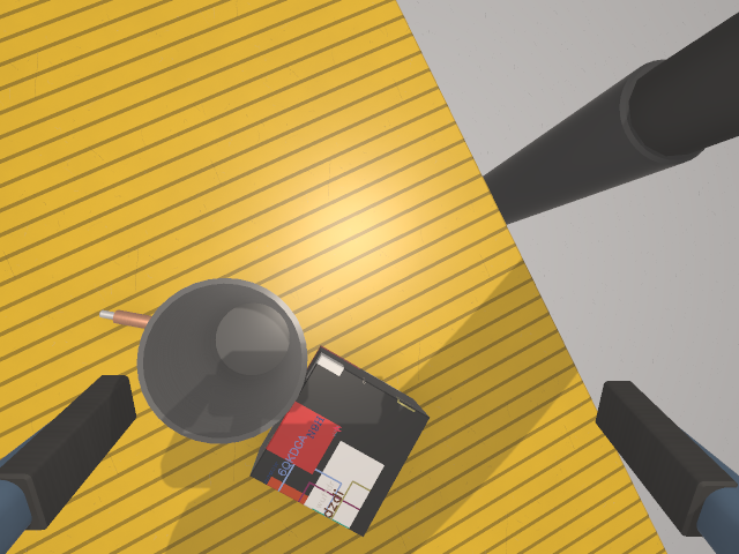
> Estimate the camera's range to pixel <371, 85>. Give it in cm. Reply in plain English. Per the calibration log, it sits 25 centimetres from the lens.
25 centimetres from the camera.
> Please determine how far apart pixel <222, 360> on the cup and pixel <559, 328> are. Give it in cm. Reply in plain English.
I get 77.7 centimetres.
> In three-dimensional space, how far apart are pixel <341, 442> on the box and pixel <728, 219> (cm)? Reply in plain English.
107.5 centimetres
